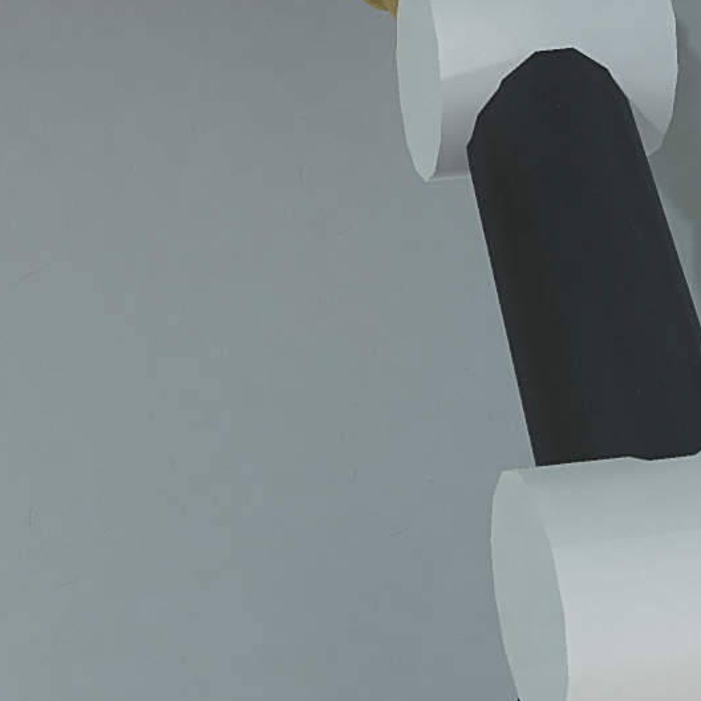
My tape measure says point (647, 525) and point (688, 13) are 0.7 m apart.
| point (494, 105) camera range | 0.627 m |
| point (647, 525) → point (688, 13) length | 0.7 m |
